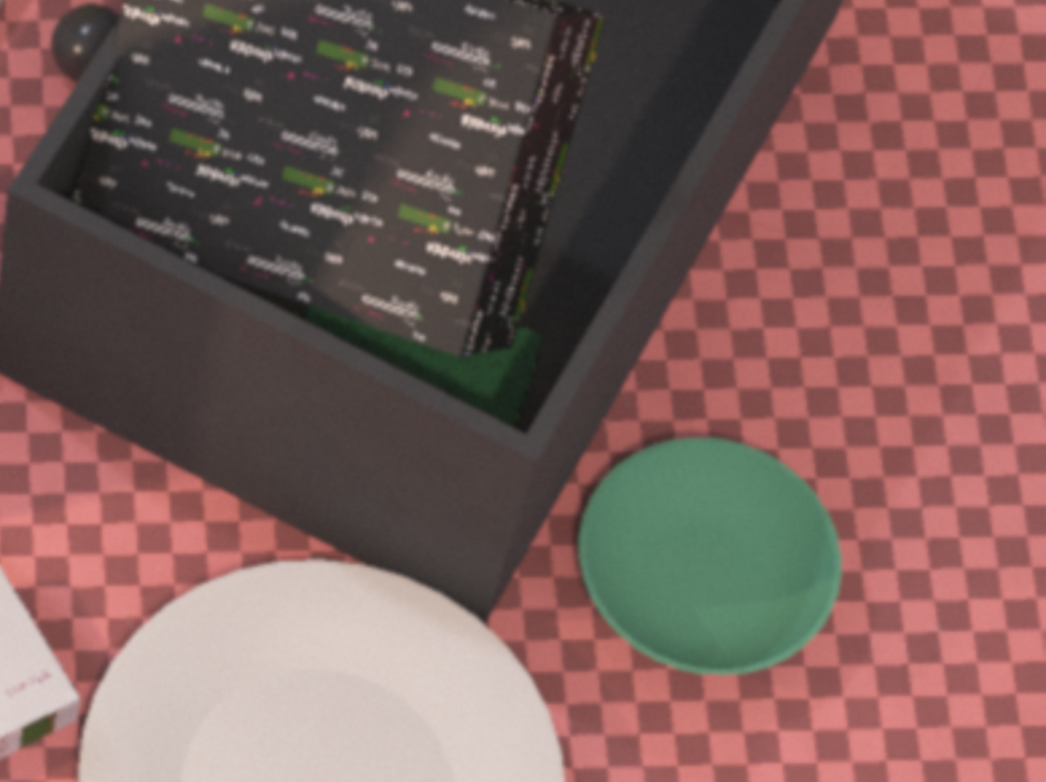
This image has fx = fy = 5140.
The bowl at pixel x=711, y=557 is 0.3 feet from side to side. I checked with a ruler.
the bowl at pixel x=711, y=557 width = 0.3 feet
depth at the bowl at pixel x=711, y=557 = 6 feet
